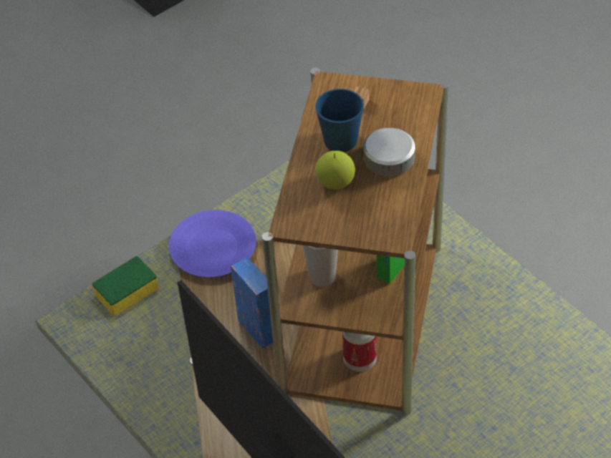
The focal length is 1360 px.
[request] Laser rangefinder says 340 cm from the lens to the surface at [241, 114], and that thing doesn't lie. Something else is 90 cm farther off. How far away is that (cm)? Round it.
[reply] That comes to 430 cm.
